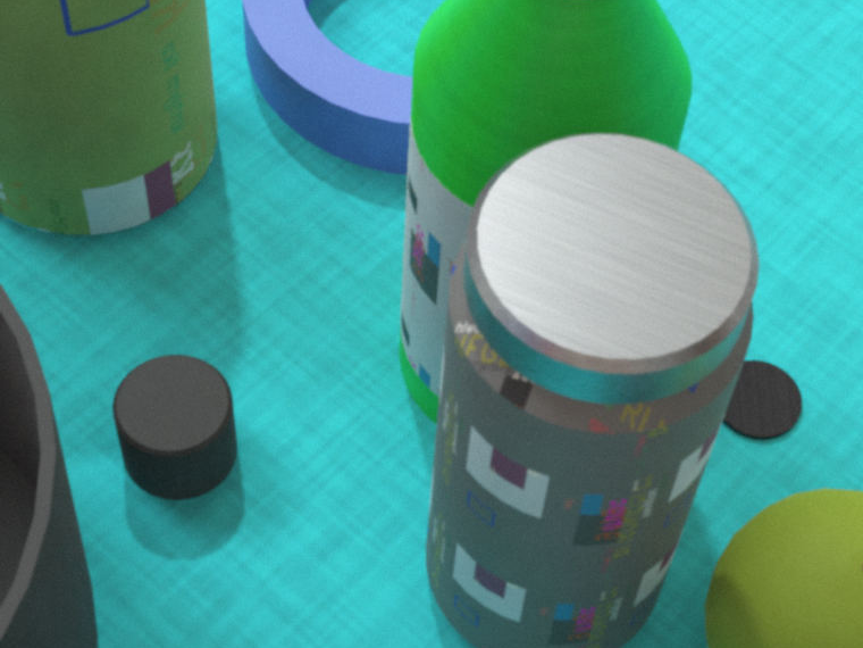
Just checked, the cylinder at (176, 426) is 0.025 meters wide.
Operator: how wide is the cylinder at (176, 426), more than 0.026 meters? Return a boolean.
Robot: false
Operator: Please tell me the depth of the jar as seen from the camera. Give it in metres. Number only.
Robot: 0.289
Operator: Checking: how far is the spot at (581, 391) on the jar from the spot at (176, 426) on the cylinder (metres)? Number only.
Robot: 0.132
